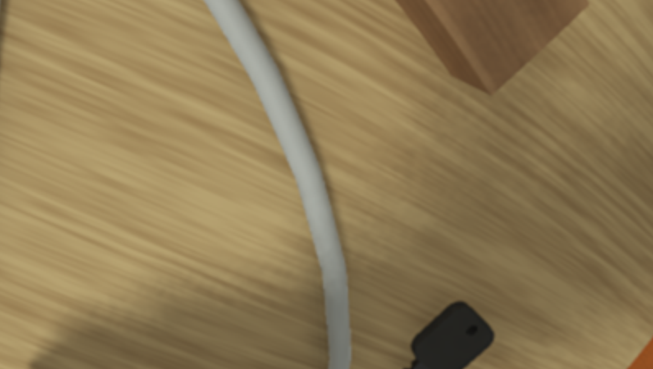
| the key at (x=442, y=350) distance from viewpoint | 0.159 metres |
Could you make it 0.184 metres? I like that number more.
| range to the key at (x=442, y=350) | 0.159 metres |
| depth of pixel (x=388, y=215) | 0.141 metres |
